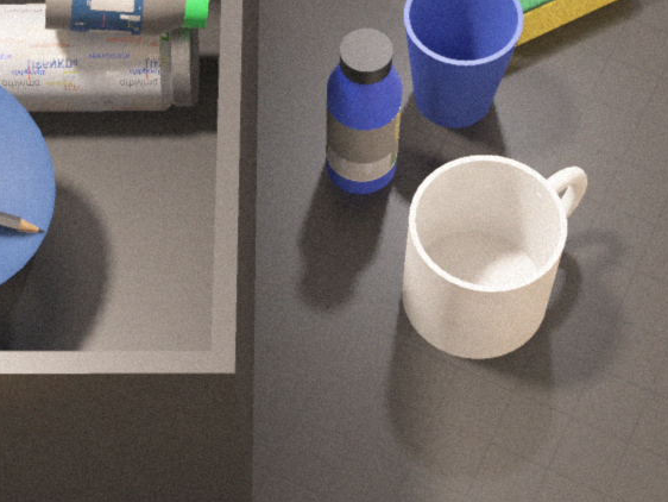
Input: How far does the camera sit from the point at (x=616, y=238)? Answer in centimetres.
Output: 98.8 centimeters
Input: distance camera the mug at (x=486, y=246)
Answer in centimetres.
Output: 98 centimeters
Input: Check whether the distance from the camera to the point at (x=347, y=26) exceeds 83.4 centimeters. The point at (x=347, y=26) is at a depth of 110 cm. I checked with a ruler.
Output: yes
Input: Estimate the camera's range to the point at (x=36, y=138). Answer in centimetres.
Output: 95.6 centimeters
